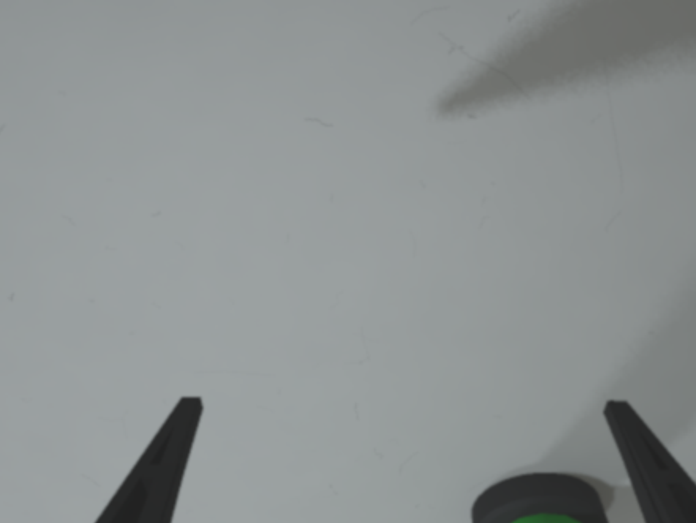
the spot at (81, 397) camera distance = 34.7 cm
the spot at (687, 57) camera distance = 21.9 cm
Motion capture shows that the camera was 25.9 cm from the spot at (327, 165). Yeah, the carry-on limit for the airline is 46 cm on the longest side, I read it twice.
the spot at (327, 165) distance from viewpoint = 25.9 cm
